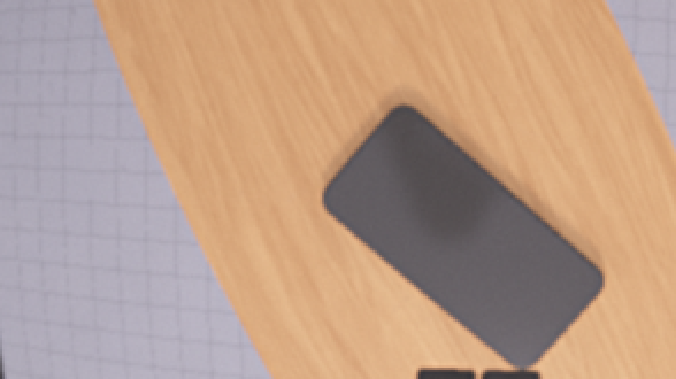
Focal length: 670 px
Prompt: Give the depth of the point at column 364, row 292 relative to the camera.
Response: 39.1 centimetres

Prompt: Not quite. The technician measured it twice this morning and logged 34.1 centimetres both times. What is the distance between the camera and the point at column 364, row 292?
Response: 34.1 centimetres

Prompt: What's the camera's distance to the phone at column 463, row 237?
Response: 32.2 centimetres

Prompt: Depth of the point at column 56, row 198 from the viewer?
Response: 36.8 centimetres

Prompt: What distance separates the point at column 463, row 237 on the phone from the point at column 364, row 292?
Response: 5.9 centimetres

